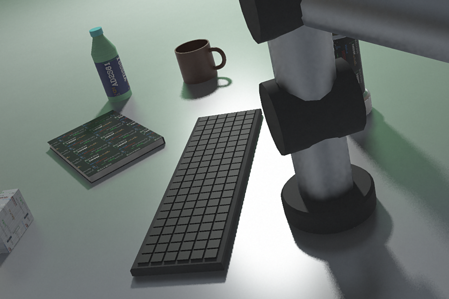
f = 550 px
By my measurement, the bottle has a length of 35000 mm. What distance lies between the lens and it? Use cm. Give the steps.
35000 mm can't be right, so I'll go by the picture.
Physical size ≈ 17.8 cm
Opposite edges: (94, 27), (121, 100)
Apparent size = √((121 − 94)² + (100 − 27)²) = 78 px
Depth = focal length × physical size ÷ apparent size = 550 × 17.8 ÷ 78 = 125.5 cm
